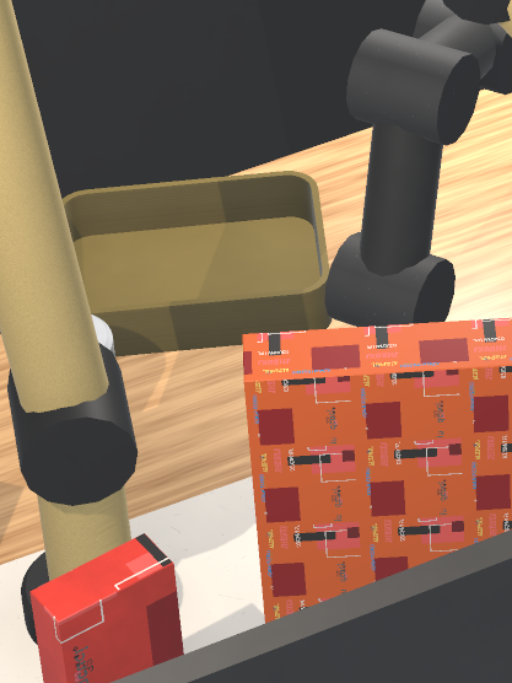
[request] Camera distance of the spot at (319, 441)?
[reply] Approx. 2.28 m.
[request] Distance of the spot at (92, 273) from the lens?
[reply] Approx. 2.8 m.
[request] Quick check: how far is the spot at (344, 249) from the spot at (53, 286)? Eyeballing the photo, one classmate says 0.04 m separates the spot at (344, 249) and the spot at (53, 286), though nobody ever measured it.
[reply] Approx. 0.4 m.
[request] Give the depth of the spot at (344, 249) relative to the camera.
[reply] Approx. 2.59 m.
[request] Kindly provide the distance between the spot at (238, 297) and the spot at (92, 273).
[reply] Approx. 0.16 m.
